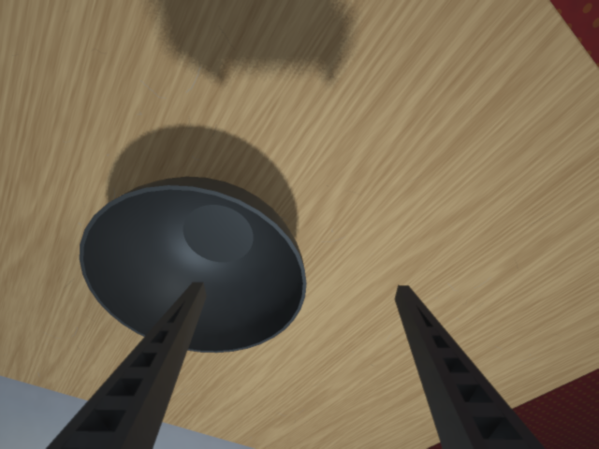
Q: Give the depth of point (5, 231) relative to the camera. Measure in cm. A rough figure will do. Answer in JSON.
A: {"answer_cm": 30}
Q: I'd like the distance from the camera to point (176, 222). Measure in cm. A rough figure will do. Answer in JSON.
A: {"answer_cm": 29}
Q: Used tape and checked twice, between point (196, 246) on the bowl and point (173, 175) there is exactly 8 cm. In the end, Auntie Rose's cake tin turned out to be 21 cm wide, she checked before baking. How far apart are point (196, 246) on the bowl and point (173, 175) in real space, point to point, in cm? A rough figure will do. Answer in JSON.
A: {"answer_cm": 8}
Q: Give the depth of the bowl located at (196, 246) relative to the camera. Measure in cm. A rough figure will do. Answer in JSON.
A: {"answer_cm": 31}
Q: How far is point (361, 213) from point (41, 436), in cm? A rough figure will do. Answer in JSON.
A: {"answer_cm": 64}
